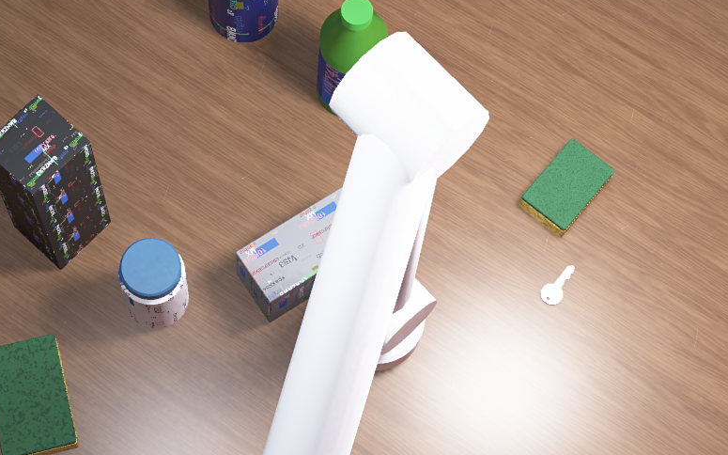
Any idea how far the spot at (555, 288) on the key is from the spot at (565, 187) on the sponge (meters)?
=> Roughly 0.102 metres.
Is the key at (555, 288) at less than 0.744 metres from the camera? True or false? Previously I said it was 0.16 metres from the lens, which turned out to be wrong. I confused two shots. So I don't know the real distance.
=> false
